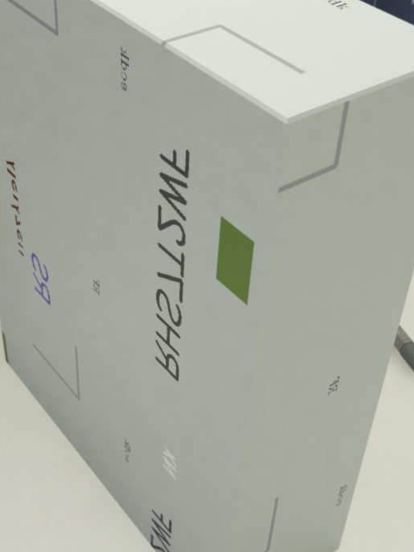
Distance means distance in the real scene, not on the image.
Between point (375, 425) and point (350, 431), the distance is 111 millimetres.
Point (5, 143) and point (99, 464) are 135 millimetres apart.
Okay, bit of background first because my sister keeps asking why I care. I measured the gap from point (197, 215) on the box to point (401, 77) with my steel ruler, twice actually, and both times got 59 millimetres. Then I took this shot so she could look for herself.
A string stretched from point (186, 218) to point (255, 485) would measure 89 millimetres.
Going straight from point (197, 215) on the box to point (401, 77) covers 59 millimetres.
